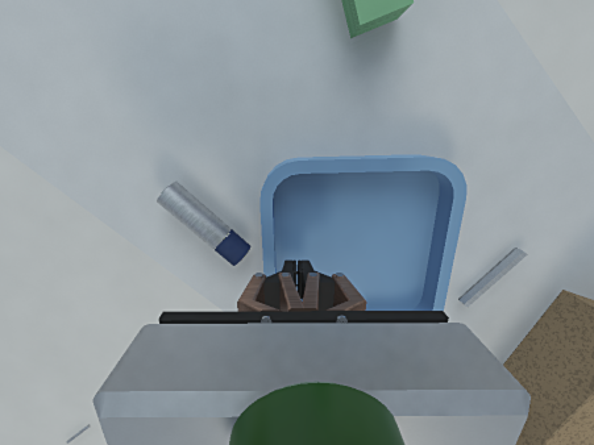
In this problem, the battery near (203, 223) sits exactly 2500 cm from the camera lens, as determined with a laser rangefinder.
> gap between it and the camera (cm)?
I think there's been a mix-up: it looks like 17.1 cm, not 2500 cm.
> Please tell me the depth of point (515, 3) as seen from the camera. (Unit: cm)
It's 15.8 cm away.
